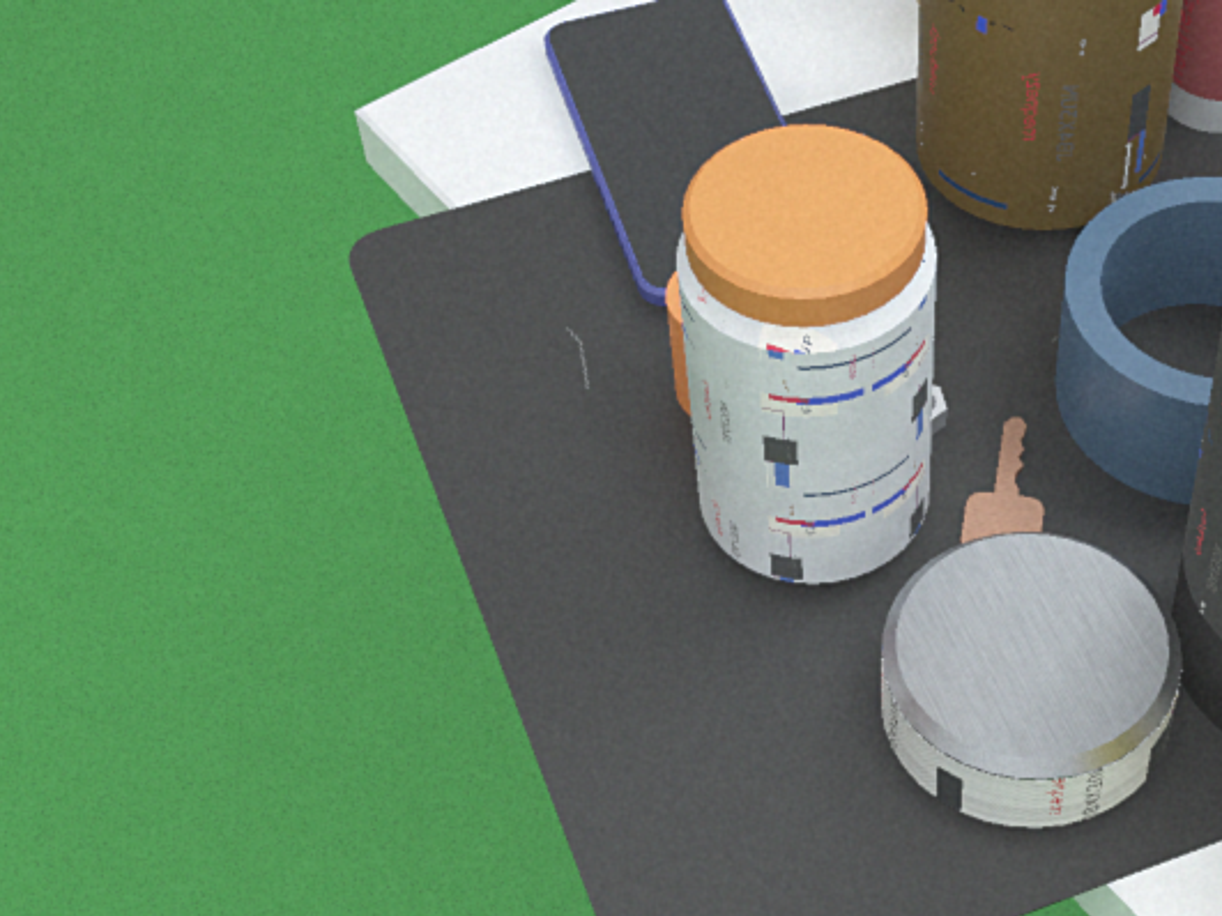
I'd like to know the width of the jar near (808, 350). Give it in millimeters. Approximately 69 millimeters.
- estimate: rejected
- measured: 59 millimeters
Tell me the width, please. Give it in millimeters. 59 millimeters wide.
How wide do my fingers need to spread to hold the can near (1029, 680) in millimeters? 71 millimeters wide.
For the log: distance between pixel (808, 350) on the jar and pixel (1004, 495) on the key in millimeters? It comes to 109 millimeters.
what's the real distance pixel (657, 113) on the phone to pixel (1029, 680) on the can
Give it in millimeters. 247 millimeters
